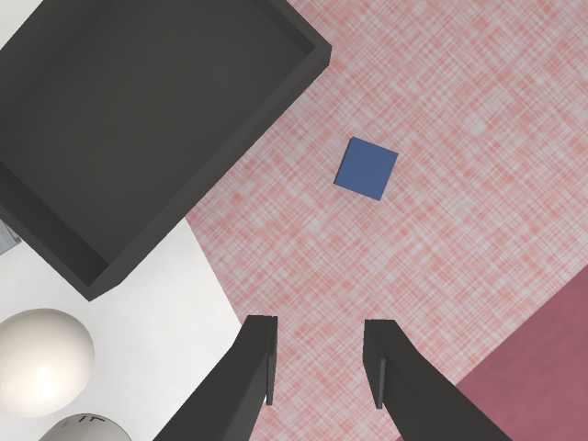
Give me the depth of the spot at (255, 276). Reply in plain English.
The distance from the camera to the spot at (255, 276) is 30.2cm.
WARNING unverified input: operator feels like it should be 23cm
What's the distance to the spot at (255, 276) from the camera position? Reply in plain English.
Seen from the camera, the spot at (255, 276) lies at a depth of 30.2cm.
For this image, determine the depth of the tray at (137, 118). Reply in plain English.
Relative to the camera, the tray at (137, 118) sits at a depth of 29.1cm.
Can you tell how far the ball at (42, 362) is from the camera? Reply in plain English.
Measured from the camera, the ball at (42, 362) is 25.4cm away.
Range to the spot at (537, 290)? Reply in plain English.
The camera is separated from the spot at (537, 290) by 29.7cm.
